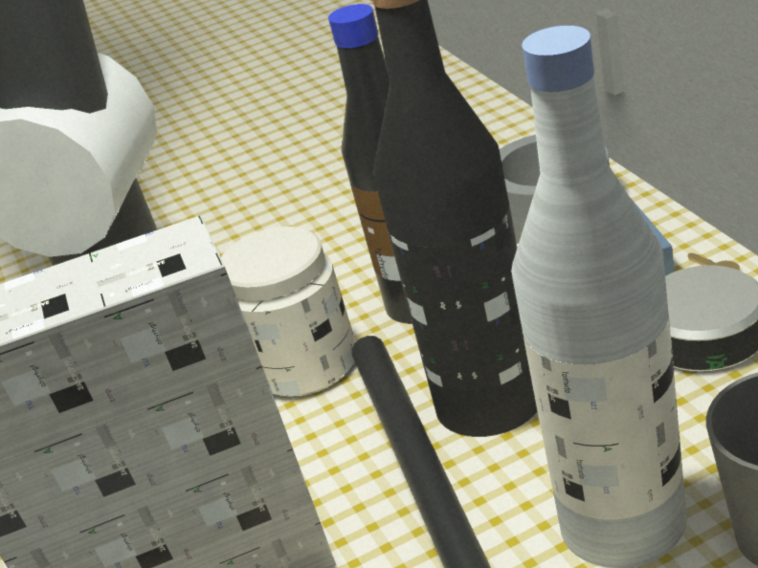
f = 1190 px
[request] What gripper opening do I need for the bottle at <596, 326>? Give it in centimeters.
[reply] 7.3
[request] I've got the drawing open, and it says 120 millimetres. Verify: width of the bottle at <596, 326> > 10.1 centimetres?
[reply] yes
